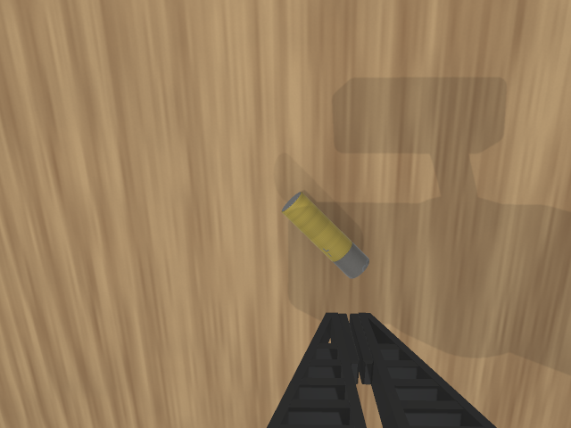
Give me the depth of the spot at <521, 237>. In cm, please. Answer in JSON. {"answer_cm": 20}
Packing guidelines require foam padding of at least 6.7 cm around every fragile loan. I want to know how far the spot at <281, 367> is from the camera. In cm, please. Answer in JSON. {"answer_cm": 22.9}
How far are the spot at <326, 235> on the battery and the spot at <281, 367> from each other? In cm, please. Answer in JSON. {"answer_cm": 9.2}
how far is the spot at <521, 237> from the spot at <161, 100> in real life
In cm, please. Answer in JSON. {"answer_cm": 19.3}
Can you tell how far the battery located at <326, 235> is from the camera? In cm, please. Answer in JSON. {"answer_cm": 18.8}
